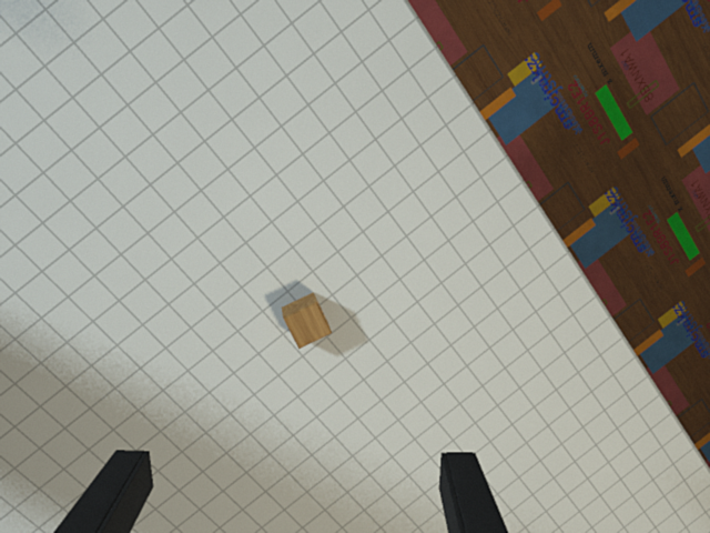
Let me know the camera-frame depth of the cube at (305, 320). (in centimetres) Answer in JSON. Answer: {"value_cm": 35.6}
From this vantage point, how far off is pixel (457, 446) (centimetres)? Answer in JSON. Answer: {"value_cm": 42.5}
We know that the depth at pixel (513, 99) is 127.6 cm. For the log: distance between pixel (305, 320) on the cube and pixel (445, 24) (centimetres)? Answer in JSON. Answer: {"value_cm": 104.6}
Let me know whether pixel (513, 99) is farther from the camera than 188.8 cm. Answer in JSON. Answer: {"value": false}
